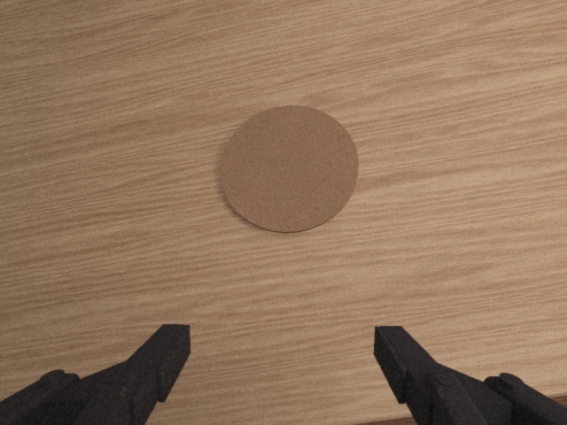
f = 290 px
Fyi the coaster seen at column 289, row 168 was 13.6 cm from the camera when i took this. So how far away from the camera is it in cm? 13.6
